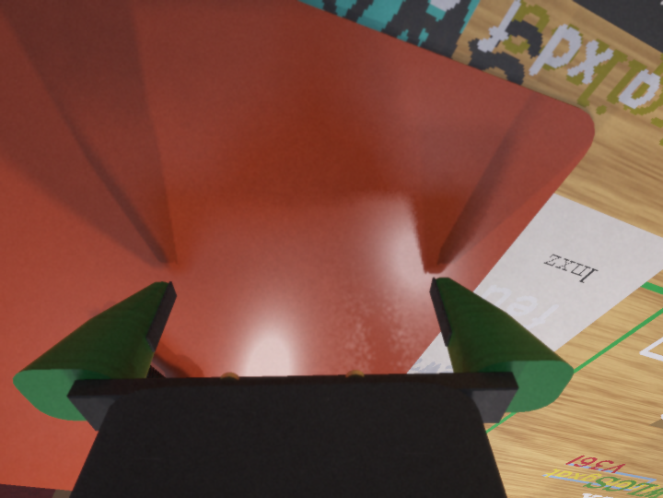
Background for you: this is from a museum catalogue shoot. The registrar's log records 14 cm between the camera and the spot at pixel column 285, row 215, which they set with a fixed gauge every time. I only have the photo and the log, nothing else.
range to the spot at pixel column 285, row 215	14 cm
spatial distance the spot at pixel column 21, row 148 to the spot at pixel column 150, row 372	11.4 cm
